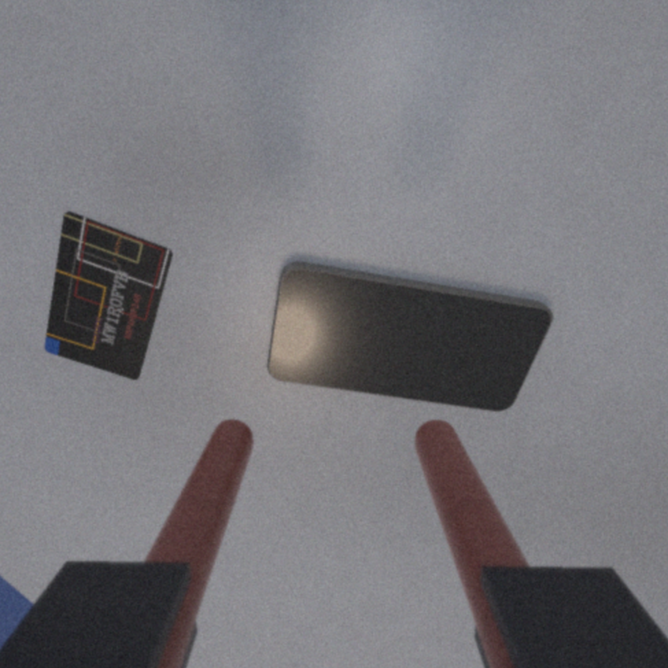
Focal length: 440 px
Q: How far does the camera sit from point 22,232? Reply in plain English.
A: Roughly 0.21 m.
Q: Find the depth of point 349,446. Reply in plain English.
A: It's 0.28 m away.
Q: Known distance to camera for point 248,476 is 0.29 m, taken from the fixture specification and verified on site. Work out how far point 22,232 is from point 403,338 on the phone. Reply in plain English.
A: It comes to 0.2 m.
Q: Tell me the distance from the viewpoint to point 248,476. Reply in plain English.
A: You said it's 0.29 m.
